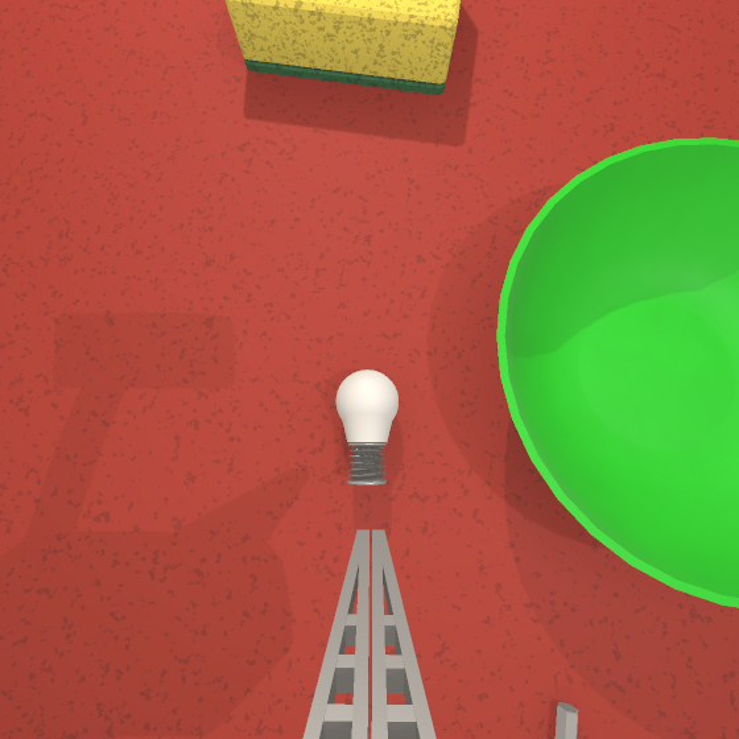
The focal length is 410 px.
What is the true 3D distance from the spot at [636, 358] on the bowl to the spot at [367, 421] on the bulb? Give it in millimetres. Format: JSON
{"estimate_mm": 131}
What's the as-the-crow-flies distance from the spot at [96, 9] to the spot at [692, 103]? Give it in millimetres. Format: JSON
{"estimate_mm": 340}
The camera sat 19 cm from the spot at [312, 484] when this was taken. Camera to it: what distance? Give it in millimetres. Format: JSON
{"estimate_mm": 190}
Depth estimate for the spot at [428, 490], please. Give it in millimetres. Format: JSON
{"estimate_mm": 189}
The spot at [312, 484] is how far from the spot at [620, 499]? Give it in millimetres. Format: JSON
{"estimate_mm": 132}
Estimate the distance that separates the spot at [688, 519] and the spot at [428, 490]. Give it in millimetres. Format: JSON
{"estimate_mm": 106}
